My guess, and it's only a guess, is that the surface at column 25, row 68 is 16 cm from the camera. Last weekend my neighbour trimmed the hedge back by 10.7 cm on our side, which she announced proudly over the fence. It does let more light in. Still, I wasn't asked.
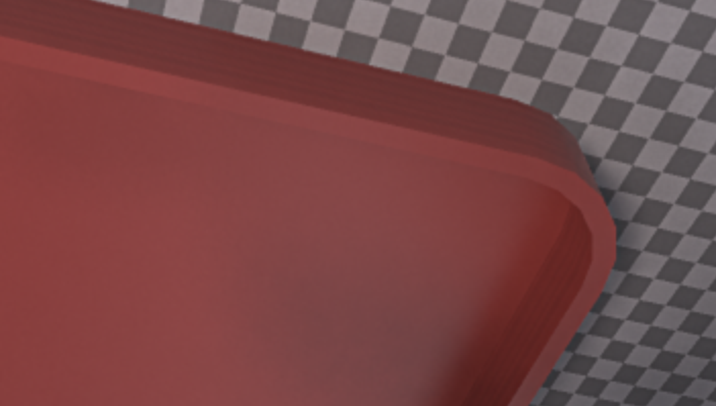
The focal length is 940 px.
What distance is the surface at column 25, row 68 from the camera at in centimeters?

21.1 cm.

